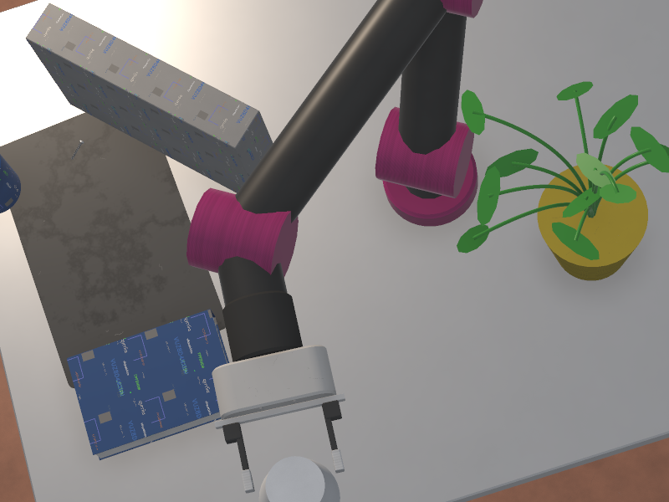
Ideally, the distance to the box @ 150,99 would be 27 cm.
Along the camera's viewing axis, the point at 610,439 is 195 cm out.
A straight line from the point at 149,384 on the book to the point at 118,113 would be 32 cm long.
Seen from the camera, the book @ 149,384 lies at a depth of 200 cm.
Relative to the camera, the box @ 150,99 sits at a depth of 194 cm.
